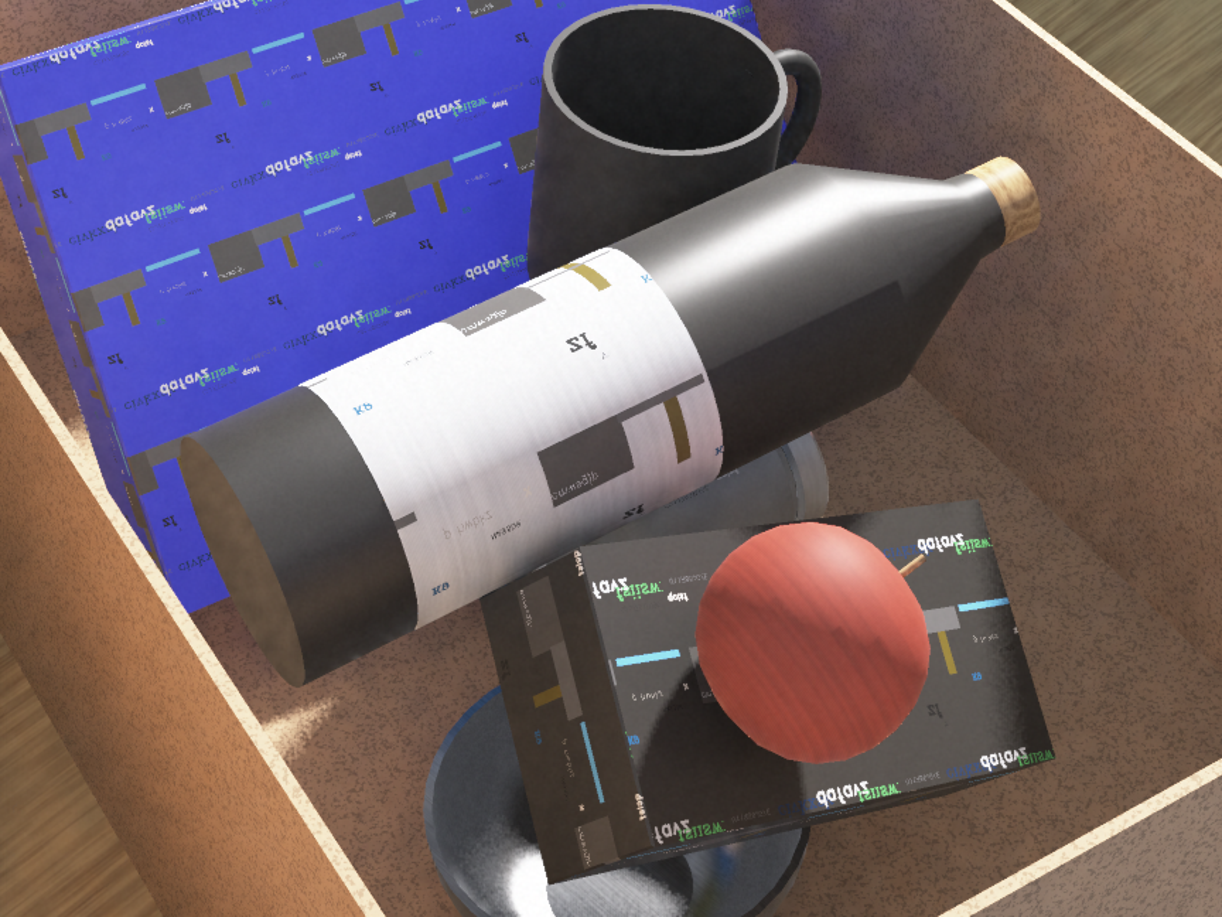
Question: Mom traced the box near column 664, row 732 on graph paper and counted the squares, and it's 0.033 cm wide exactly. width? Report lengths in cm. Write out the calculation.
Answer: 0.033 cm can't be right, so I'll go by the picture.
Depth ≈ 84.1 cm
Edges: (733, 527), (801, 827)
Apparent span = √((801 - 733)² + (827 - 527)²) = 308 px
Focal length ≈ 2590 px
Physical span = depth × apparent span / focal length = 84.1 × 308 / 2590 = 10.0 cm
